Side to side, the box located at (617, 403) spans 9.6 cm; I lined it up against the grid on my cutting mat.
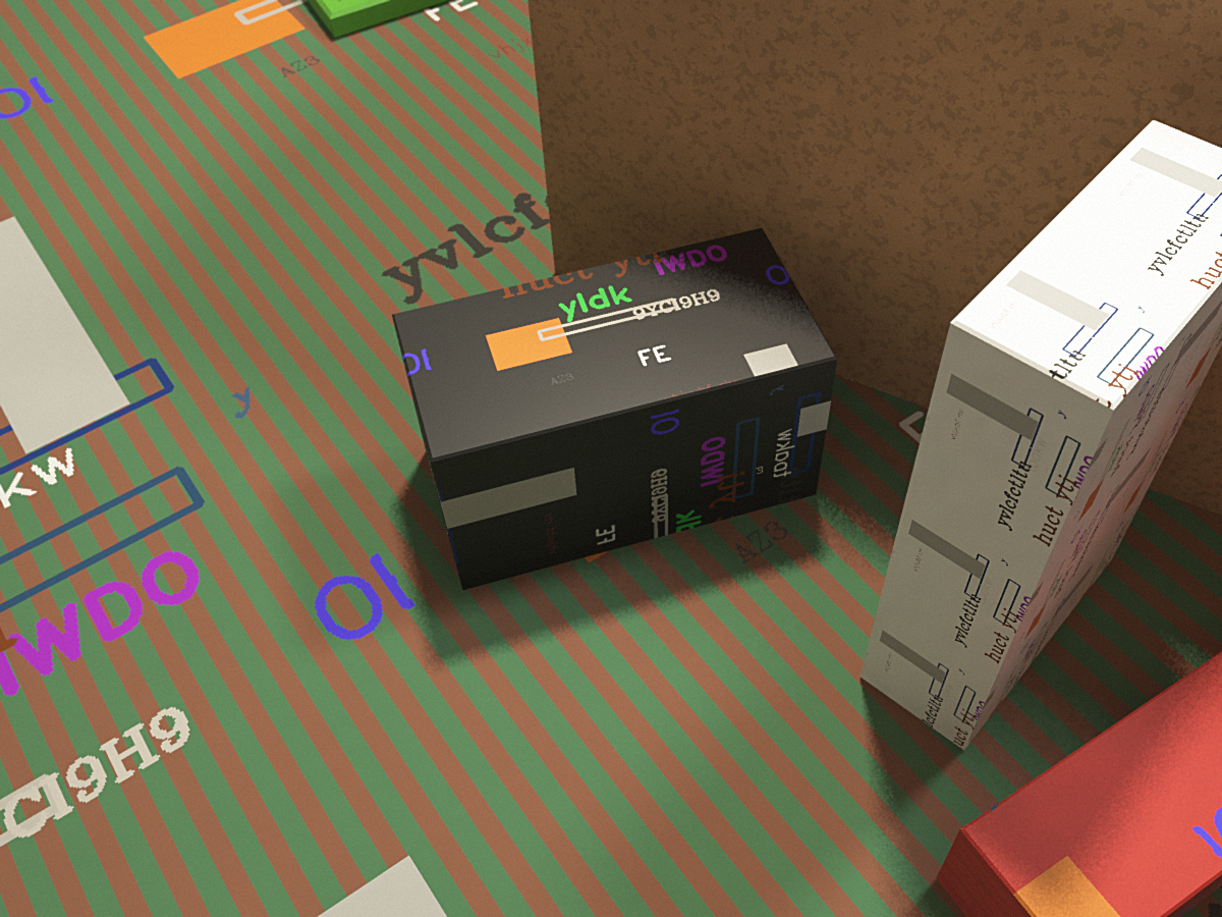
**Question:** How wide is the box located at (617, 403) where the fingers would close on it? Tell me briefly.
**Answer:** I'll go with the given 9.6 cm.

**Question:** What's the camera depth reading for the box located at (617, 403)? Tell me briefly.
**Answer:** Depth: 27.6 cm.

